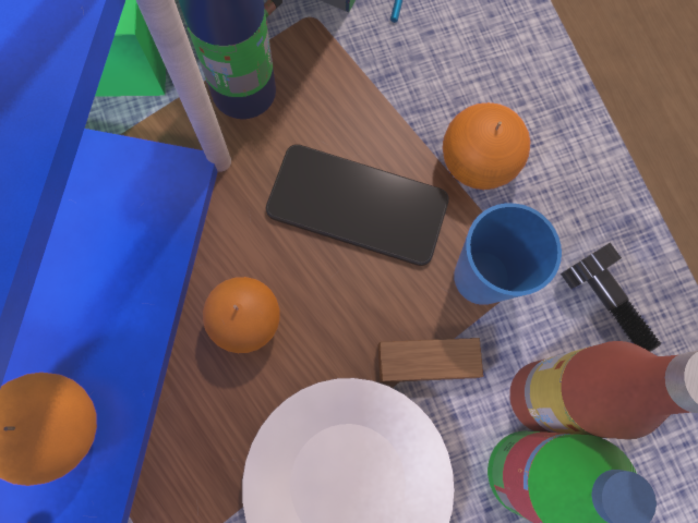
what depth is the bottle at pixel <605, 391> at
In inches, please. It's roughly 14 inches from the lens.
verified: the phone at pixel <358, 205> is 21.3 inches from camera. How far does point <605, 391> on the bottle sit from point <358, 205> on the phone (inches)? Straight line: 10.4 inches.
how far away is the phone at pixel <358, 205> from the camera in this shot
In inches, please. I'll go with the given 21.3 inches.
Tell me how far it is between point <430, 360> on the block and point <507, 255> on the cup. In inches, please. It comes to 4.4 inches.
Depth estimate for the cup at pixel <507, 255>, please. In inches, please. Depth: 20.6 inches.
